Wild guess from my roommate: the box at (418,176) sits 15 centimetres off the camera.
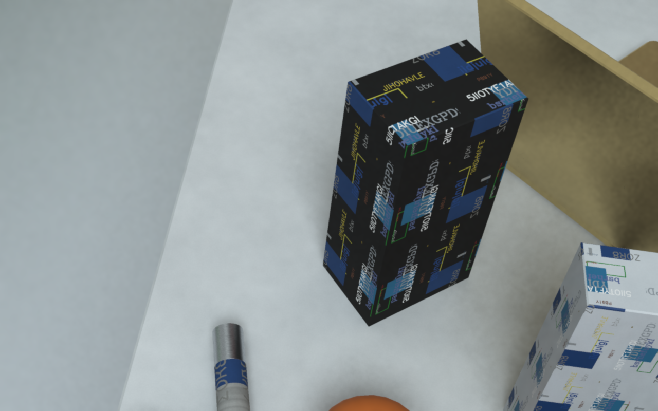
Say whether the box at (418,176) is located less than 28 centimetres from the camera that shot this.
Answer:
Nope
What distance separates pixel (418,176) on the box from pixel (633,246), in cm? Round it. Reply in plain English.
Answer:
A straight line from pixel (418,176) on the box to pixel (633,246) would be 23 centimetres long.
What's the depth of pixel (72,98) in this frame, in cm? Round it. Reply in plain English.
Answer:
The z-distance from the camera to pixel (72,98) is 166 centimetres.
